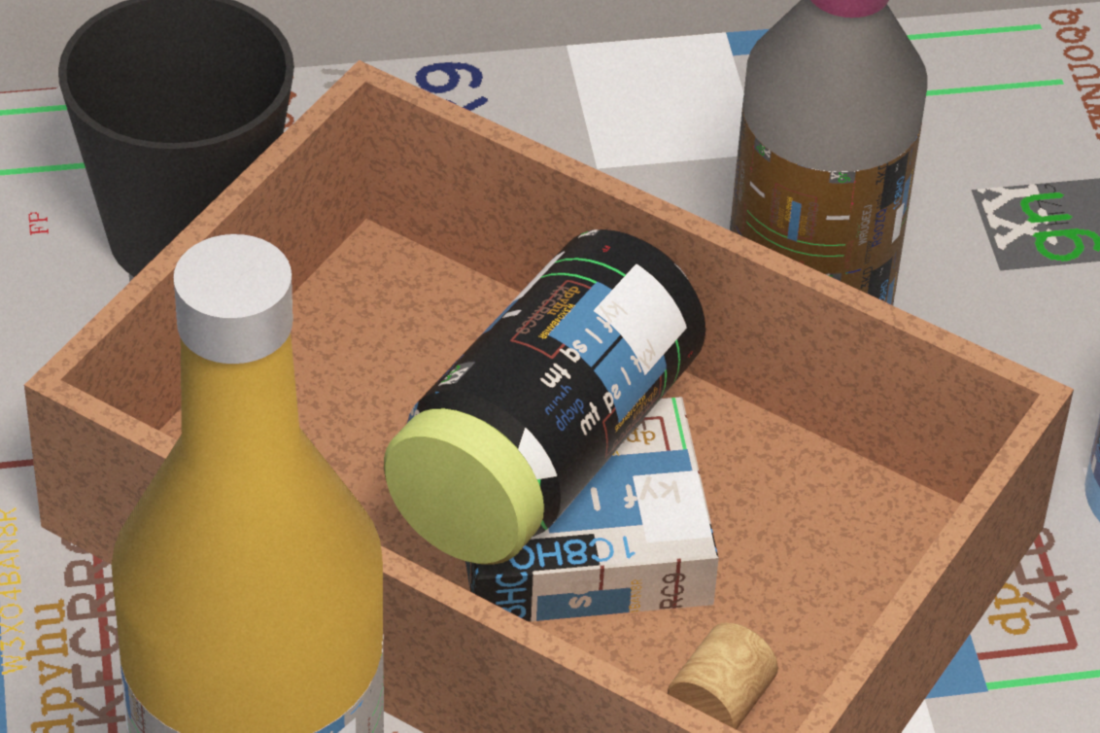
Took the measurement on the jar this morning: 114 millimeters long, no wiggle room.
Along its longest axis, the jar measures 114 millimeters.
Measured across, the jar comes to 52 millimeters.
